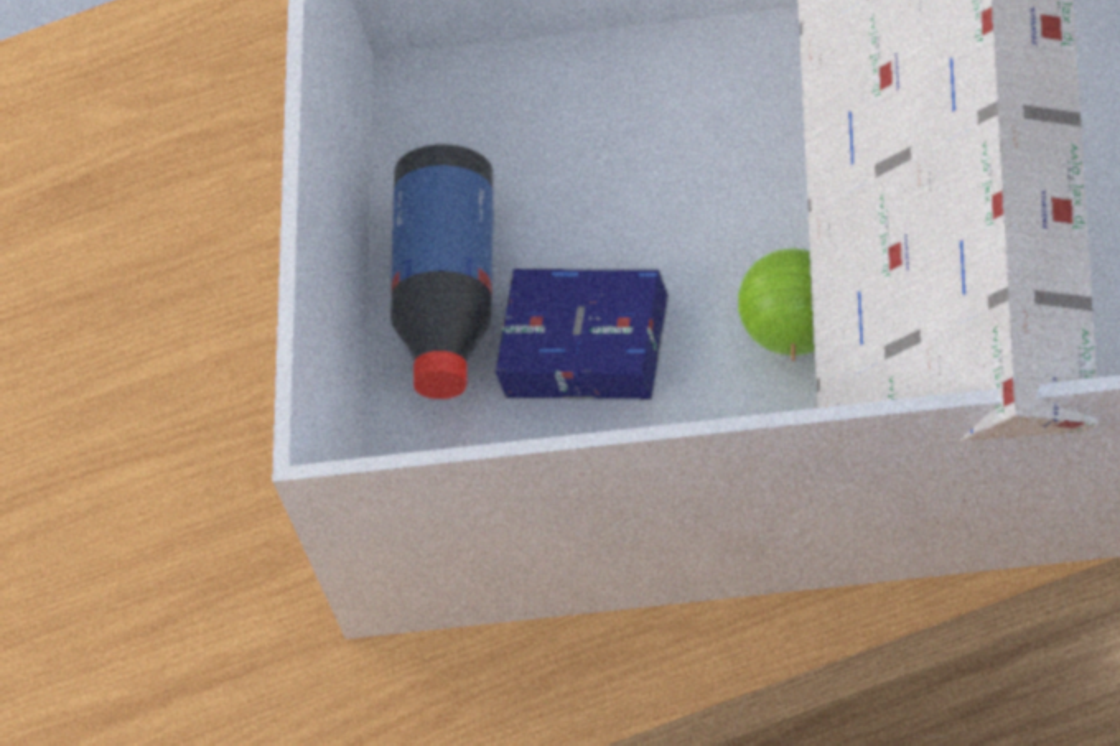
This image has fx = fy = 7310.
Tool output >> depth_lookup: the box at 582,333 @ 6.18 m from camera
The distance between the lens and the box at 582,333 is 6.18 m.
